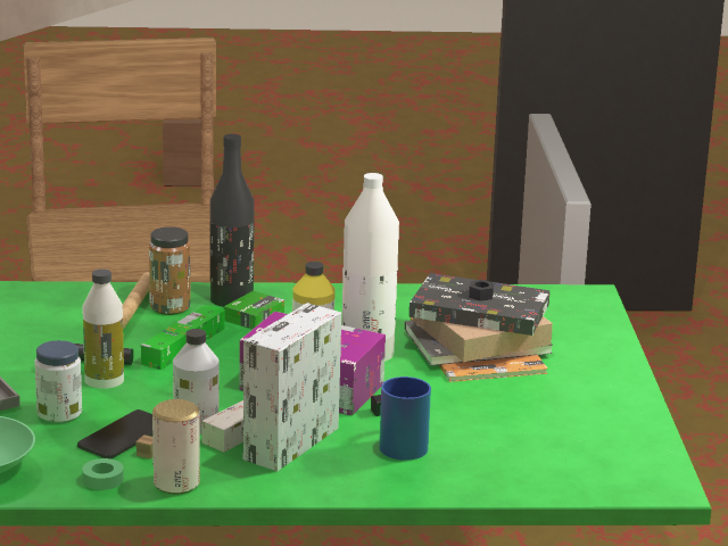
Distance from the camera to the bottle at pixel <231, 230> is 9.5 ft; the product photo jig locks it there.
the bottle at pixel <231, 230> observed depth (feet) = 9.5
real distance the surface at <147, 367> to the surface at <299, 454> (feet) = 1.1
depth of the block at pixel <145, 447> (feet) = 8.2
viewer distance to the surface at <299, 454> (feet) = 8.2
